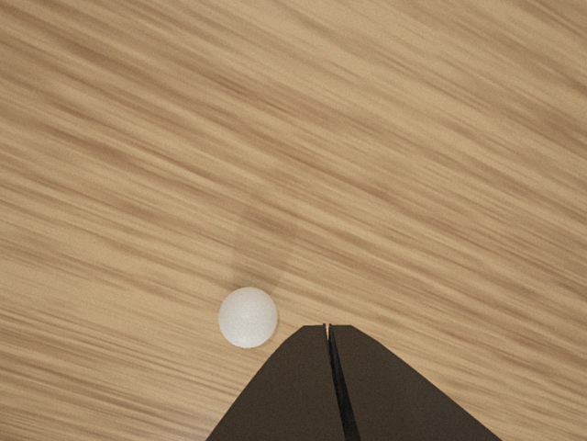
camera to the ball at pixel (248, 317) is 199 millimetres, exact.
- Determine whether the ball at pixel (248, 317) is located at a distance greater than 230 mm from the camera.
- No.
